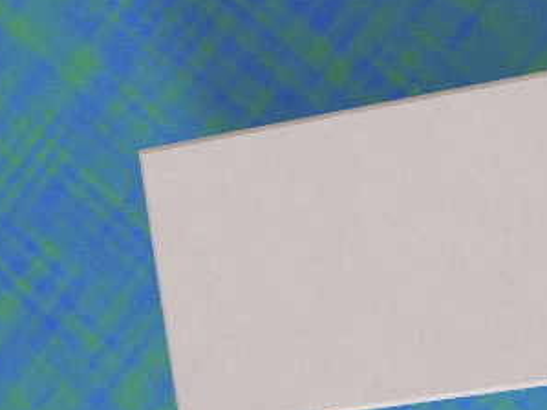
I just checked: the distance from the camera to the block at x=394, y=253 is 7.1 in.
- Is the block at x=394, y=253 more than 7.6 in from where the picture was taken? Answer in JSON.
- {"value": false}
